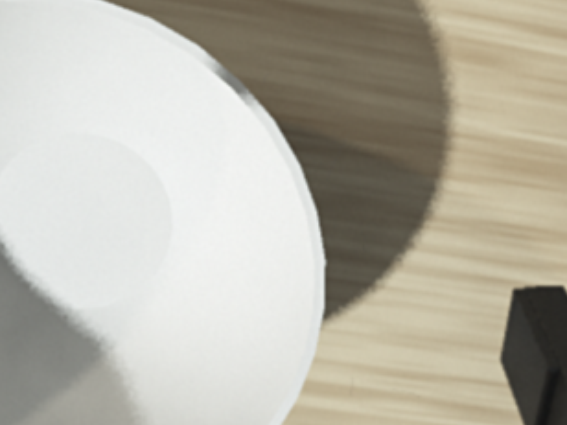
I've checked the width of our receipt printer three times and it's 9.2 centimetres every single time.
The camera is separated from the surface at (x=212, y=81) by 22 centimetres.
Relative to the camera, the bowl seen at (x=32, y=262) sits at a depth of 27 centimetres.
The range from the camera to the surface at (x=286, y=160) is 20 centimetres.
